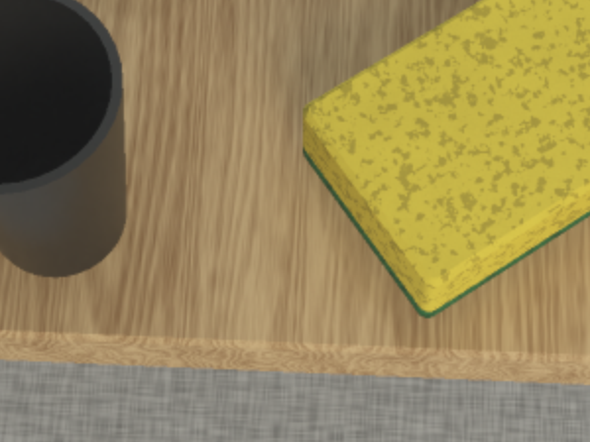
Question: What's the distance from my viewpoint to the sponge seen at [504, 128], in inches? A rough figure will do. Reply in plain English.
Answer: The distance between the lens and the sponge seen at [504, 128] is 19 inches.

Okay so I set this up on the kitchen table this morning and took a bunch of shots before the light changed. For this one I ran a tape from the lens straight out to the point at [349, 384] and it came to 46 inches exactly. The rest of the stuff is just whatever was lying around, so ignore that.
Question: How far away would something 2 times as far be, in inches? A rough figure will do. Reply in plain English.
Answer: Going by the figure you gave, it's 92 inches.

